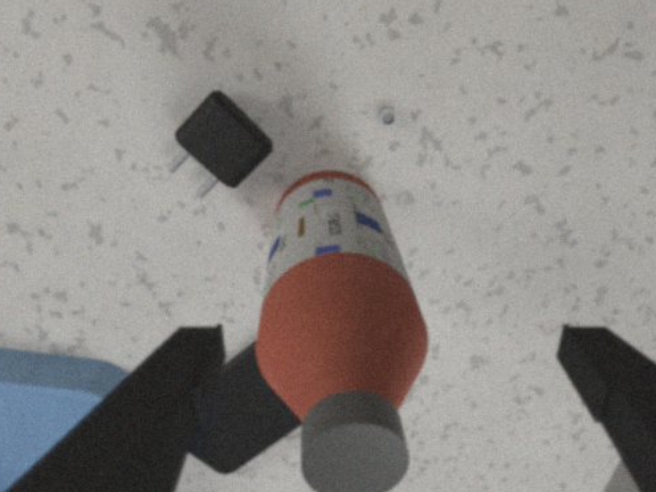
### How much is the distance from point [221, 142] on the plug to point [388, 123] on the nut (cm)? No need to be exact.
Looks like 9 cm.

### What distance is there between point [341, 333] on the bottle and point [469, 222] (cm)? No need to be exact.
roughly 16 cm

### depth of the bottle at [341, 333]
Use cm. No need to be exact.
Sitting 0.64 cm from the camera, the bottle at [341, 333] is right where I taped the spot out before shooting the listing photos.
Roughly 16 cm. The 0.64 cm figure must have the wrong number or unit.

